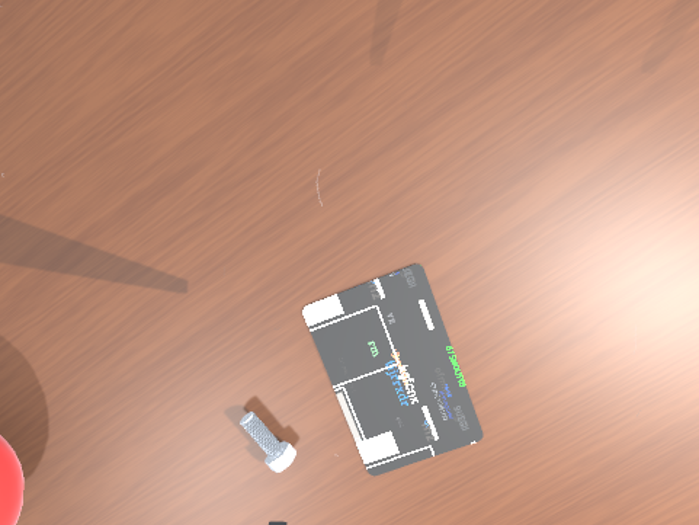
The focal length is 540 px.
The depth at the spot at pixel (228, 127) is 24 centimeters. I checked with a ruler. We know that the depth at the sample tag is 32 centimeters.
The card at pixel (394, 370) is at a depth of 26.5 centimeters.
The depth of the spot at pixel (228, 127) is 24 centimeters.
